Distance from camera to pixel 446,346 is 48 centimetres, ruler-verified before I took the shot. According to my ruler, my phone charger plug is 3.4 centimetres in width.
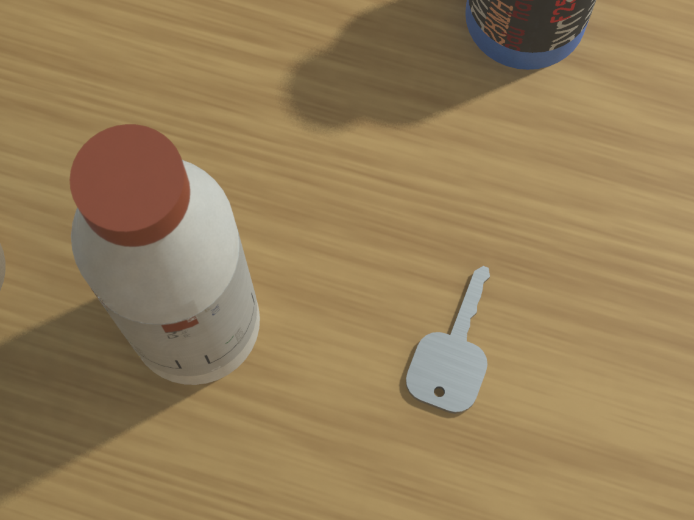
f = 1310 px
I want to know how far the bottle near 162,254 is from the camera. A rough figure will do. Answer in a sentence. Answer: It's 36 centimetres away.
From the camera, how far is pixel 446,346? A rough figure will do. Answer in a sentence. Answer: I'll go with the given 48 centimetres.
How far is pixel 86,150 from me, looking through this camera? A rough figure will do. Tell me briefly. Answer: Depth: 35 centimetres.
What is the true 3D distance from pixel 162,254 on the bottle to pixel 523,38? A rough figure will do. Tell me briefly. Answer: Straight line: 19 centimetres.
